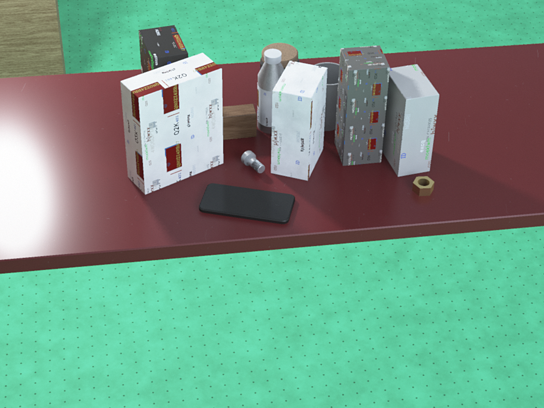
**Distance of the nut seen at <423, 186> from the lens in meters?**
1.97 meters

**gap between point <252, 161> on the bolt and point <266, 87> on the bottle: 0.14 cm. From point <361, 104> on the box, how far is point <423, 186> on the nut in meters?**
0.17 meters

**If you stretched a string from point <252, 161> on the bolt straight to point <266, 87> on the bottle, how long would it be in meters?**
About 0.14 meters, going by the photo. Is 0.14 cm a typo?

